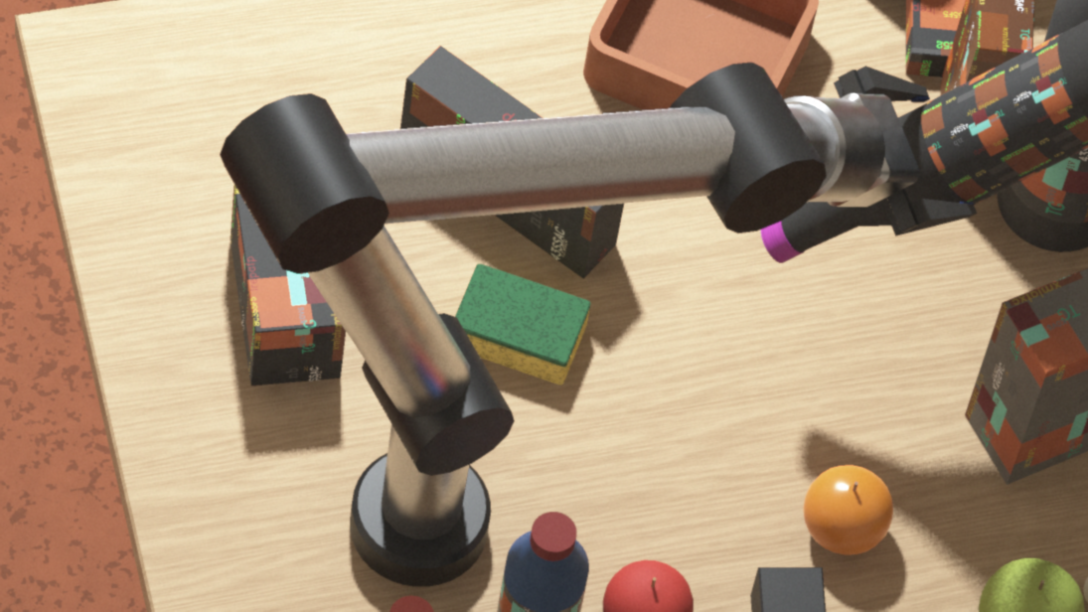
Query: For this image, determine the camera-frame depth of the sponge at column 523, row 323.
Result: Depth: 3.43 meters.
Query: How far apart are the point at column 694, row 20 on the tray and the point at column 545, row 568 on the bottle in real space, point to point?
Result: Somewhere around 0.56 meters.
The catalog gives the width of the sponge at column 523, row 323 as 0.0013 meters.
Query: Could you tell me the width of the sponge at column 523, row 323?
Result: About 0.06 meters, going by the photo. Is 0.0013 meters a typo?
